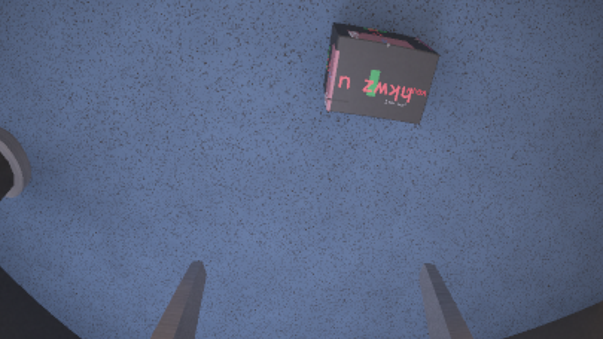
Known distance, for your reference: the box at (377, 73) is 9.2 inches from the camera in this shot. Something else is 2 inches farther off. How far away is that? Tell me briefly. That comes to 11.2 inches.
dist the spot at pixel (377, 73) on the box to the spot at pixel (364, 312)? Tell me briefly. 15.7 inches
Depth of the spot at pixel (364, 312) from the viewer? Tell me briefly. Depth: 19.6 inches.
